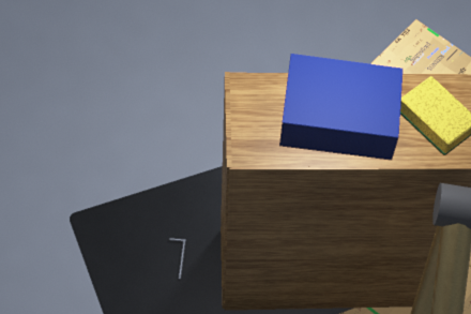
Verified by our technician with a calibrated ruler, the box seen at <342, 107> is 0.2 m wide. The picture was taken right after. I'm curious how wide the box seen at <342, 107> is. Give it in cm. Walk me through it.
True size = 20.0 cm (from the question)
There's nothing to calculate: the width is 20.0 cm.
